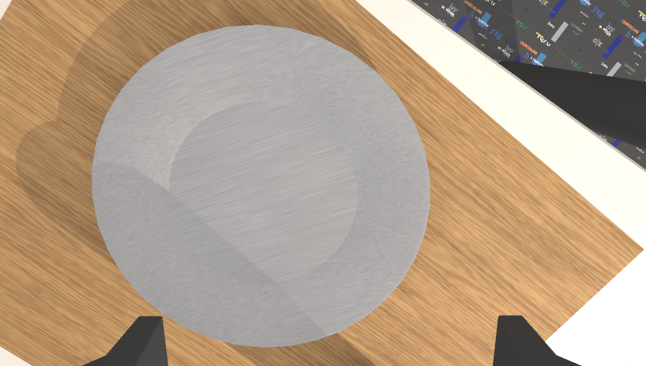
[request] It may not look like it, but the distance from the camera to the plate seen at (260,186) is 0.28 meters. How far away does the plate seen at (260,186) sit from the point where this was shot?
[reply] 0.28 meters
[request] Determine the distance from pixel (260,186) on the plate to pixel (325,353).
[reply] 0.117 meters
